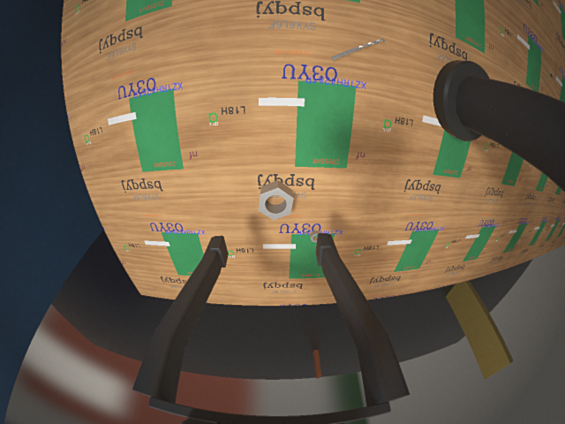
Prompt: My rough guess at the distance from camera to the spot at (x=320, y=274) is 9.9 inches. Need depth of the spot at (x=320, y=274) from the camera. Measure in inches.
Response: Roughly 11.7 inches.

